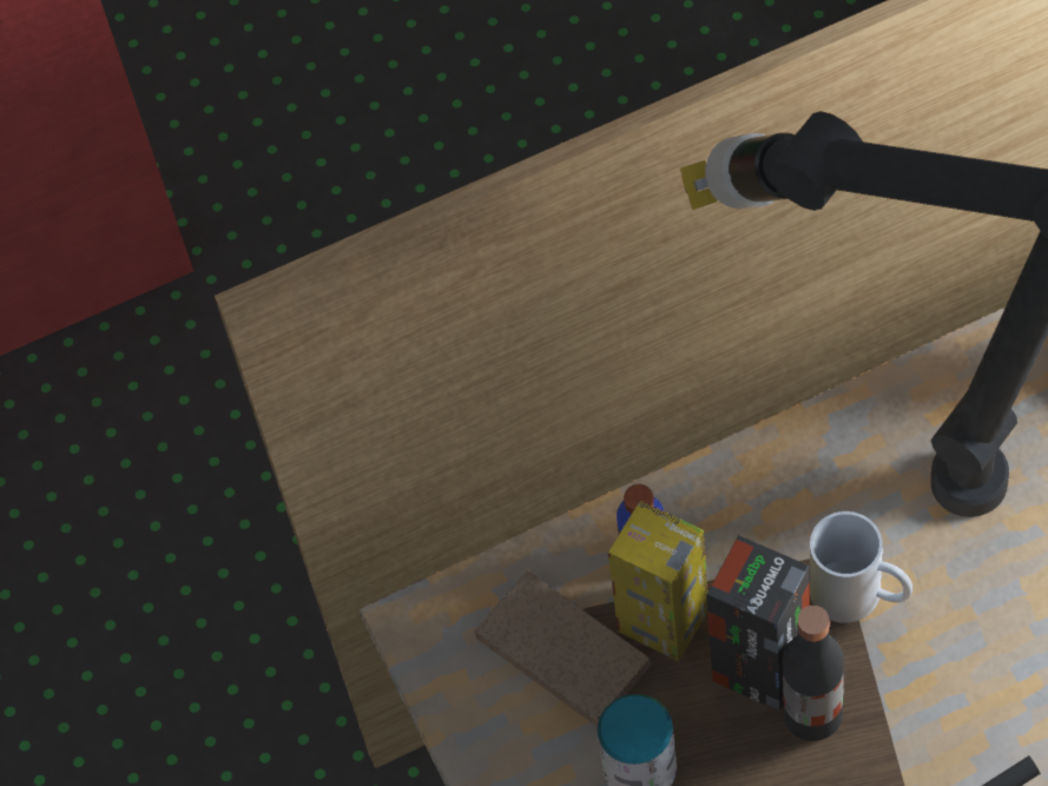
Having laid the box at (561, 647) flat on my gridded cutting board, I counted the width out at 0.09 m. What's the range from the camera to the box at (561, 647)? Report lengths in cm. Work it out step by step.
Actual size ≈ 9.0 cm (given)
Edge pixels: (537, 683), (587, 614)
Apparent size = √((587 − 537)² + (683 − 614)²) = 85 px
Focal length ≈ 3030 px
Distance from the camera = focal length × actual size / apparent size = 3030 × 9.0 / 85 = 320.8 cm
